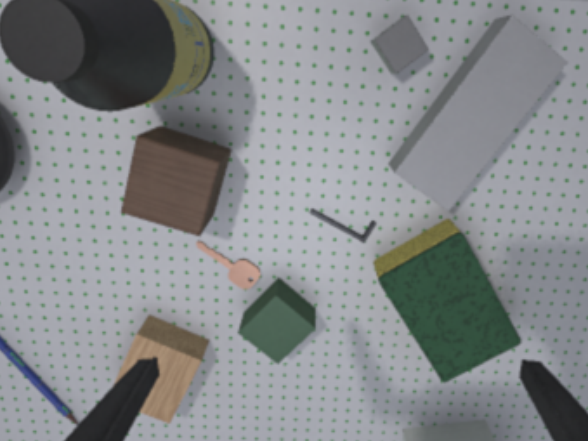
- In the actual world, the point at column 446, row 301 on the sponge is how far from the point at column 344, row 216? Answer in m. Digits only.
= 0.099
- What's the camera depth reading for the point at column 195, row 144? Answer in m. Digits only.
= 0.34
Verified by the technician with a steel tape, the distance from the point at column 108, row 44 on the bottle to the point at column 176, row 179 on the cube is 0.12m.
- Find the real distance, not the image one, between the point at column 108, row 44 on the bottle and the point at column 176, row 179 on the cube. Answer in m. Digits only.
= 0.12
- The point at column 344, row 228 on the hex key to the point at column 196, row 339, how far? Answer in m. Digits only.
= 0.151
